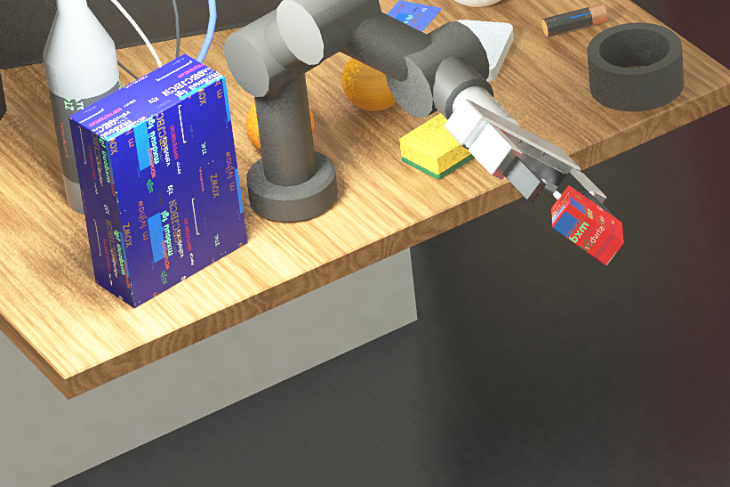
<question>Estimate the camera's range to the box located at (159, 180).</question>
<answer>12.9 feet.</answer>
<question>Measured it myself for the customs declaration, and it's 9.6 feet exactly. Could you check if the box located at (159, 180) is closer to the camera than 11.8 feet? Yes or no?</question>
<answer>Yes.</answer>
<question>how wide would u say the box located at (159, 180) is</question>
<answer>0.4 feet.</answer>
